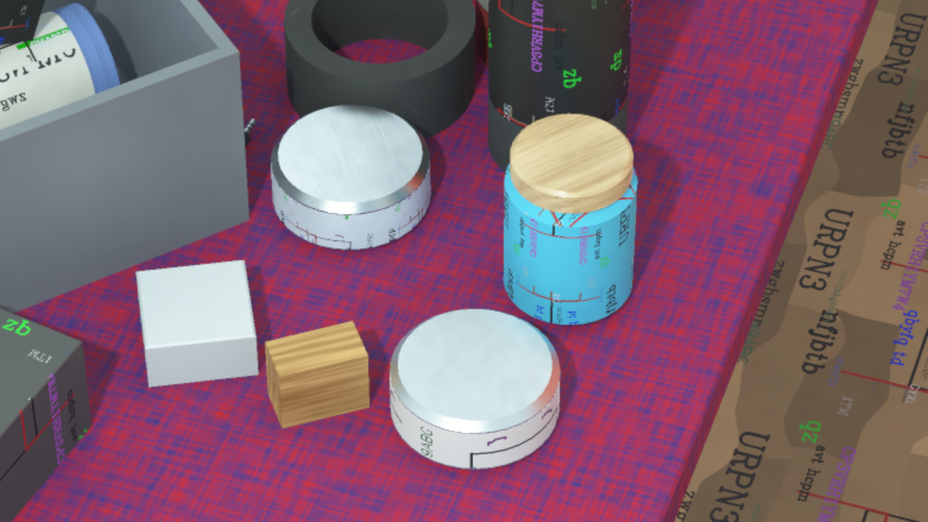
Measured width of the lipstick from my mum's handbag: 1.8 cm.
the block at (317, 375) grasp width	5 cm
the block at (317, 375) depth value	167 cm
